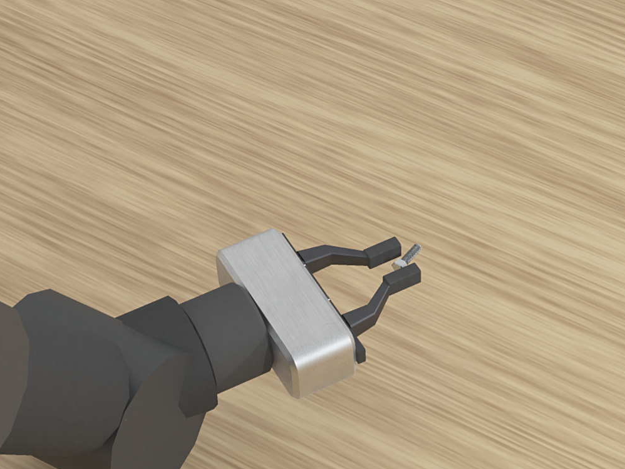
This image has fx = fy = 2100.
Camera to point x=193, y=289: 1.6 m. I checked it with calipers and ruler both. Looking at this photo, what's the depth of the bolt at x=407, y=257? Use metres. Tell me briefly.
It's 1.46 m away.

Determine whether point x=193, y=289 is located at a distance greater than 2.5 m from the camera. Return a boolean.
False

